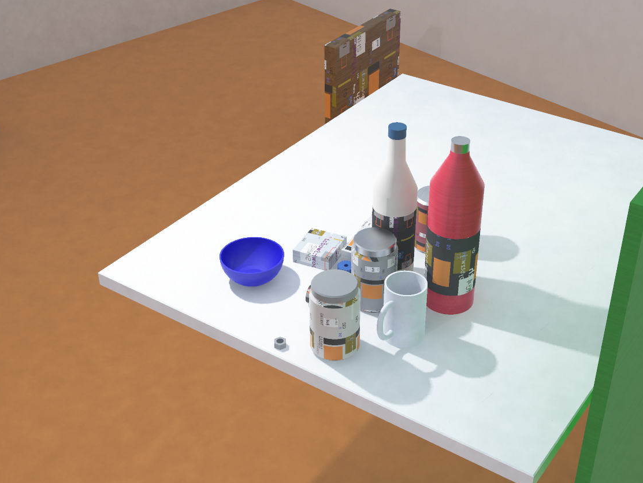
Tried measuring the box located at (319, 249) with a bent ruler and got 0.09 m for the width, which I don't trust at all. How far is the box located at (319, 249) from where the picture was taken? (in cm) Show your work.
True span ~ 8.2 cm
Endpoints: (297, 243), (340, 254)
Span in the image = sqrt((340 - 297)**2 + (254 - 243)**2) = 44 px
Focal length ~ 960 px
Distance from the camera = focal length * true span / span in the image = 960 * 8.2 / 44 = 178.9 cm
